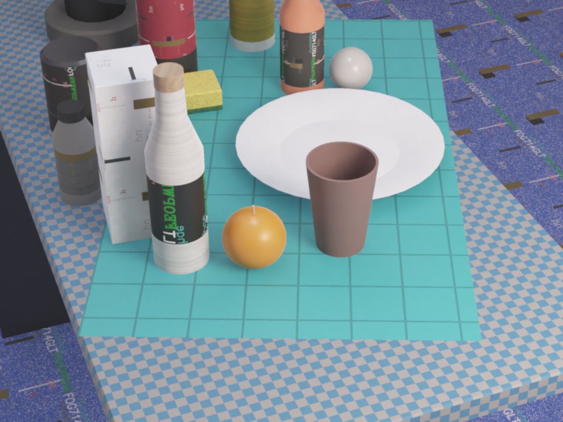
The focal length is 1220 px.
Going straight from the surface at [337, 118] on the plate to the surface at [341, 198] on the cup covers 0.3 m.
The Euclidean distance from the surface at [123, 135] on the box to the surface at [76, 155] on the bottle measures 0.1 m.
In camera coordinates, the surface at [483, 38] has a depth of 3.6 m.
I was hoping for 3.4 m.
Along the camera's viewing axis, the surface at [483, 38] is 3.6 m out.
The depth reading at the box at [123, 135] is 1.3 m.
